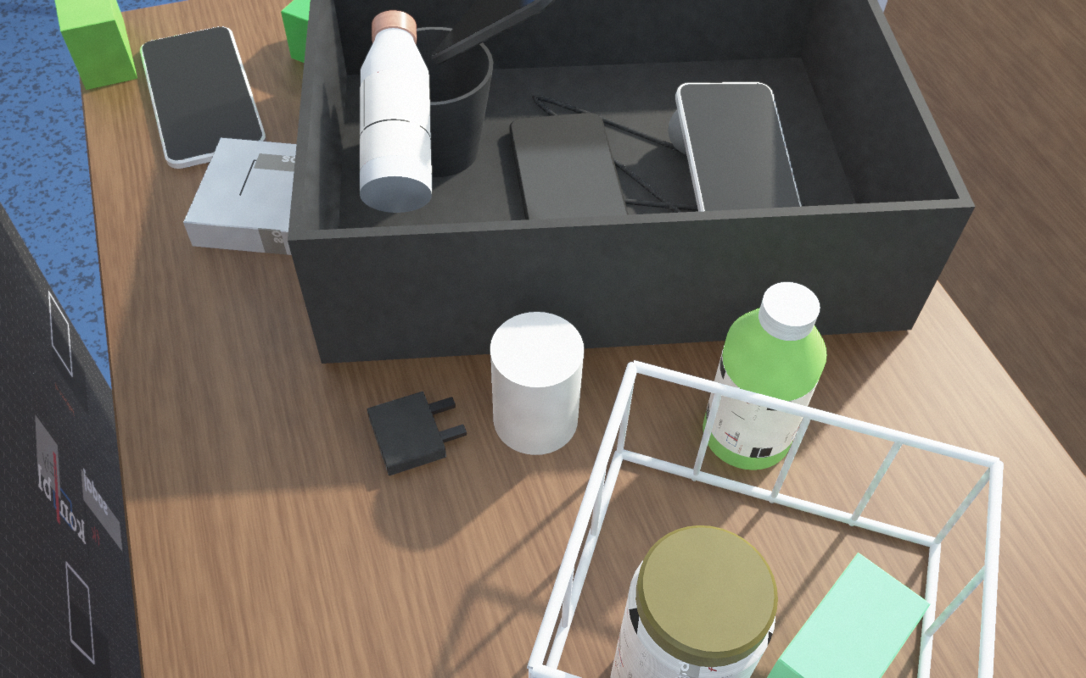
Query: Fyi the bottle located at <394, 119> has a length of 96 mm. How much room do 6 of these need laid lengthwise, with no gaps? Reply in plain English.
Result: Going by the figure you gave, it's 576 mm.
